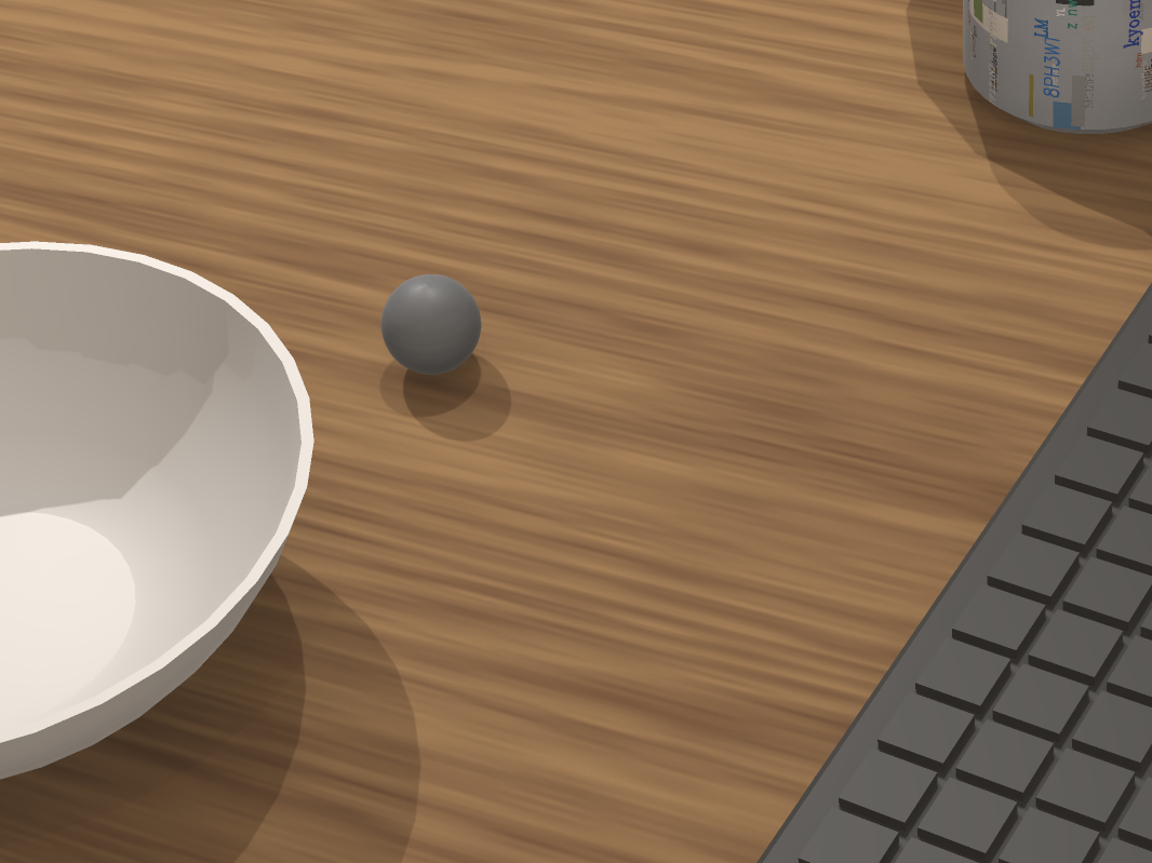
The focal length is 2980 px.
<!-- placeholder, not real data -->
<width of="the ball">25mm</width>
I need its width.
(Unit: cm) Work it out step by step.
Distance from the camera ≈ 78.7 cm
Edges: (382, 324), (480, 324)
Apparent size = 480 - 382 = 98 px
Physical size = distance from the camera · apparent size / focal length = 78.7 · 98 / 2980 = 2.6 cm
